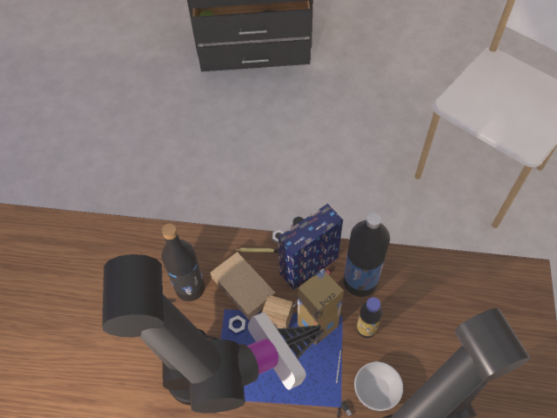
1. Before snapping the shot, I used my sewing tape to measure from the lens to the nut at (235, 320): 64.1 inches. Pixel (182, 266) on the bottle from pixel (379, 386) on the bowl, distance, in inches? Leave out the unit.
23.4
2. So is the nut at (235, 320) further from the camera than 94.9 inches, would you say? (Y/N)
N
